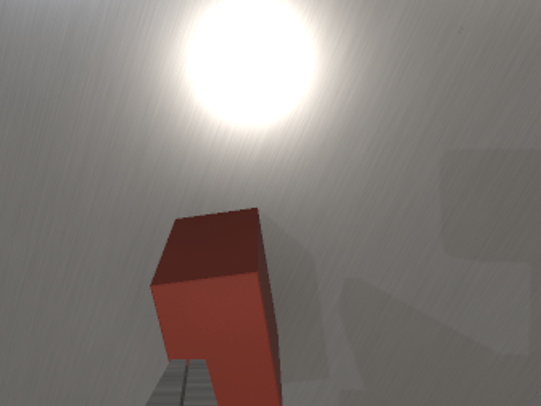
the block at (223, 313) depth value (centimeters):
16.6
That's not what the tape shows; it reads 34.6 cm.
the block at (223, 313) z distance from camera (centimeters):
34.6
